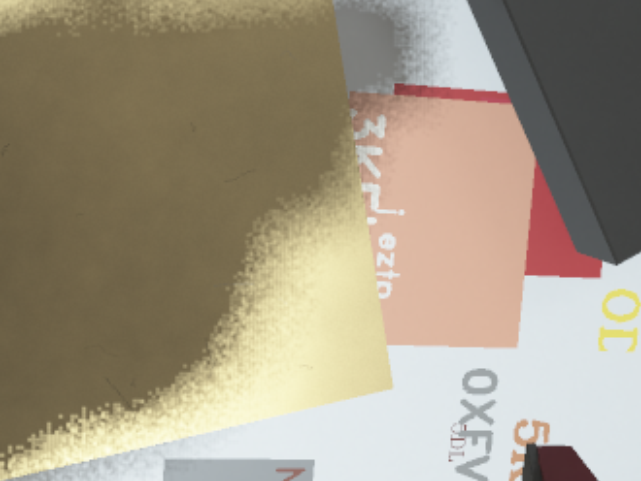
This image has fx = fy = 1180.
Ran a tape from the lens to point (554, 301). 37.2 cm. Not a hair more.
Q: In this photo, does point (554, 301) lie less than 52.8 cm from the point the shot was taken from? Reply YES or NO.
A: YES
